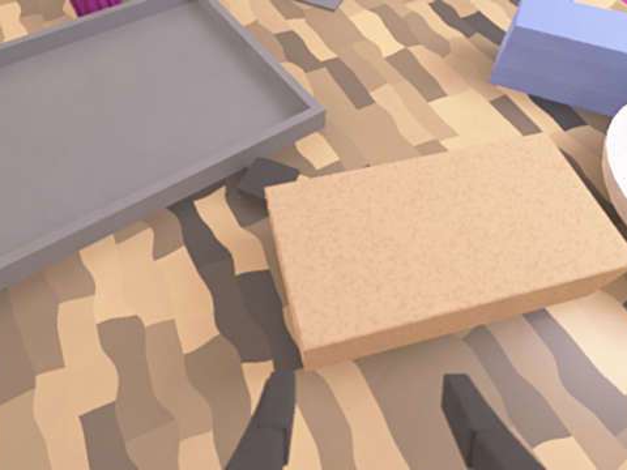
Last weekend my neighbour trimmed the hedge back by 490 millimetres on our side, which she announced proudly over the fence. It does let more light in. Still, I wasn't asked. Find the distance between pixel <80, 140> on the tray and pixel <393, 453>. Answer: The distance is about 242 millimetres.
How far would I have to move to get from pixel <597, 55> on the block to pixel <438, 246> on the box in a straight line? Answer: Around 174 millimetres.
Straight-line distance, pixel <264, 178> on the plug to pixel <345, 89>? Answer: 97 millimetres or so.
